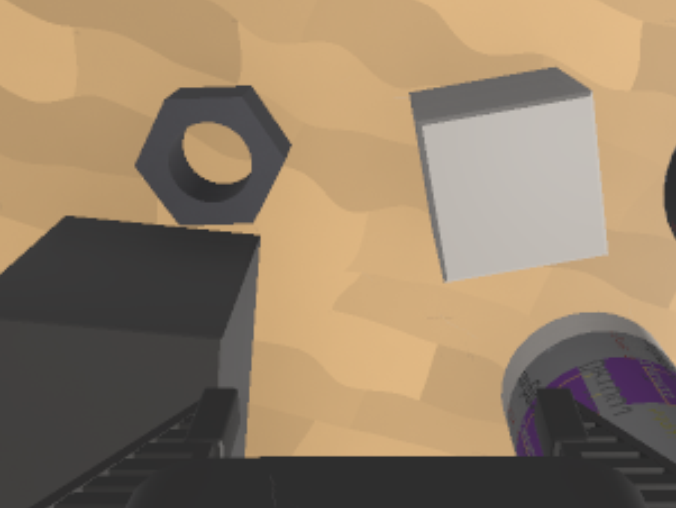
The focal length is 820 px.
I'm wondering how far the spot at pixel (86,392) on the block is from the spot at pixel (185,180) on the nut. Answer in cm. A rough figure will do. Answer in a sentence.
Measured point to point, the spot at pixel (185,180) on the nut and the spot at pixel (86,392) on the block are 7 centimeters apart.
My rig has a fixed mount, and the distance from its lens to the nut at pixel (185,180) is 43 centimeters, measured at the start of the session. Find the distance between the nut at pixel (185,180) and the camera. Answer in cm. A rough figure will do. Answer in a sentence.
In camera coordinates, the nut at pixel (185,180) has a depth of 43 centimeters.
